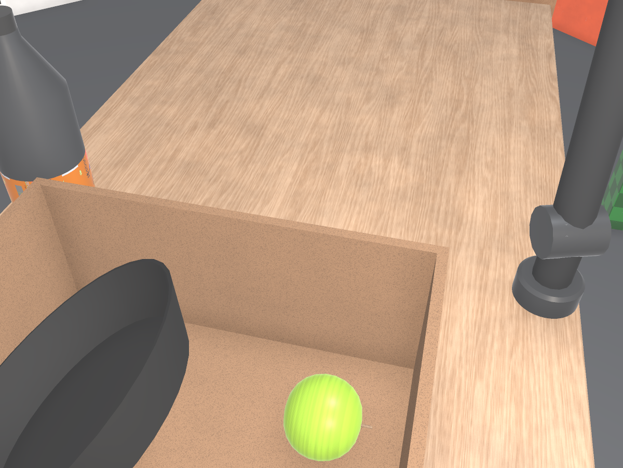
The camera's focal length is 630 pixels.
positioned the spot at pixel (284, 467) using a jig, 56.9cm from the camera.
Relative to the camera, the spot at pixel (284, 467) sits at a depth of 56.9cm.
